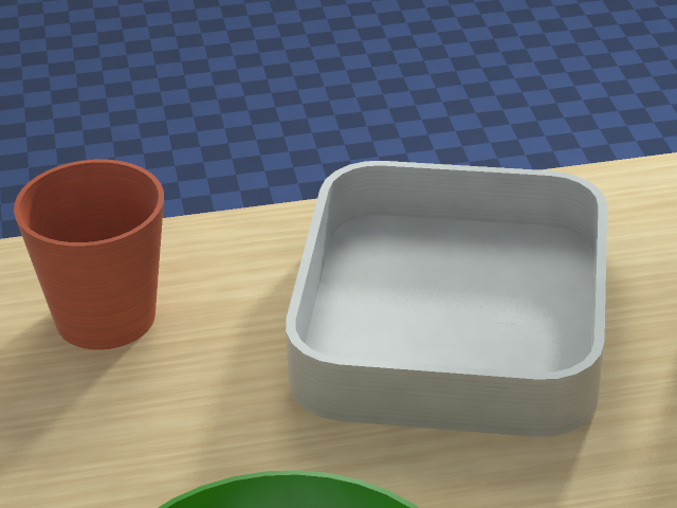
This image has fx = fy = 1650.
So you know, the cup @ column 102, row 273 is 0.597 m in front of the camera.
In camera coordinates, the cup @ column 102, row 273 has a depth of 0.597 m.
